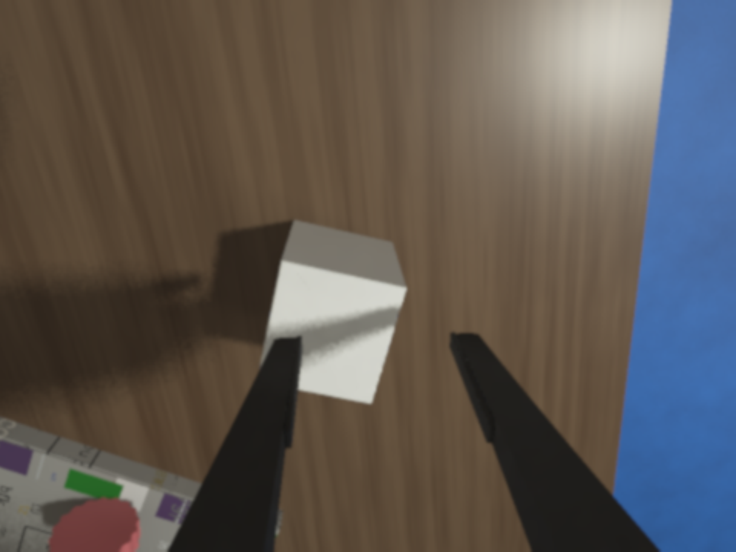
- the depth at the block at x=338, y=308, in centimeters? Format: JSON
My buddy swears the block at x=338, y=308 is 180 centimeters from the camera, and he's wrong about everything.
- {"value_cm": 17.7}
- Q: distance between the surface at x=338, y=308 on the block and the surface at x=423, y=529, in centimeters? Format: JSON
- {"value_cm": 17.4}
